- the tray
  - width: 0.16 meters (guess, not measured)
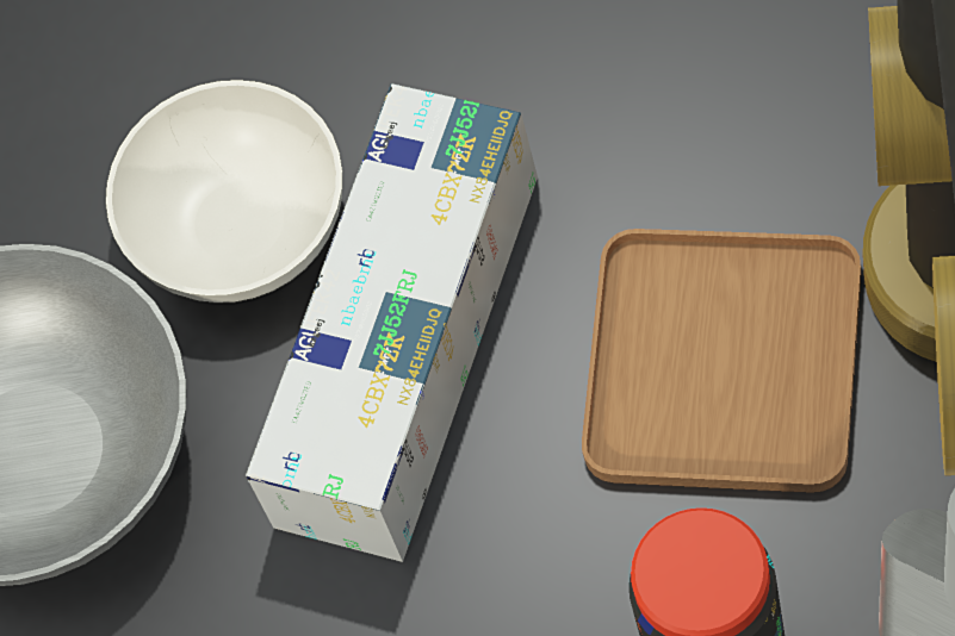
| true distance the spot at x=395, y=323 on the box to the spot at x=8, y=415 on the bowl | 0.22 meters |
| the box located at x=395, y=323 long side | 0.23 meters |
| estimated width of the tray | 0.13 meters |
